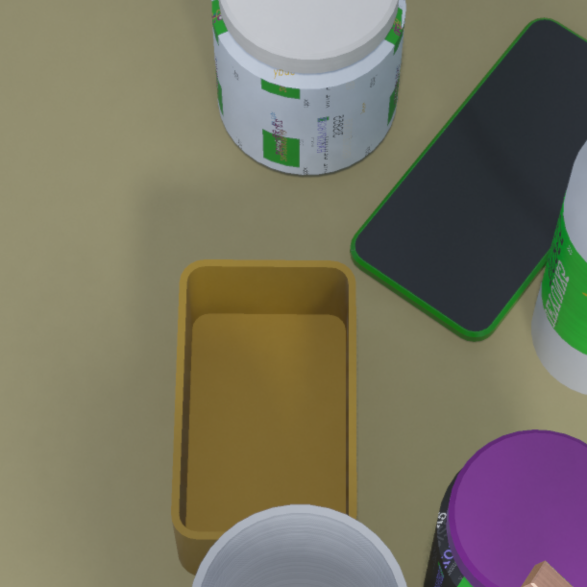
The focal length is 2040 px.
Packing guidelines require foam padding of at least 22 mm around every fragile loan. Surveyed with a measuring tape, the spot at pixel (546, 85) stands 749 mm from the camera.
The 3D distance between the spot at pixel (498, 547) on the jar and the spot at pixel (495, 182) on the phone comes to 201 mm.
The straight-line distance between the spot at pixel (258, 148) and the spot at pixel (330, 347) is 77 mm.
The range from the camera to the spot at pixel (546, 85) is 749 mm.
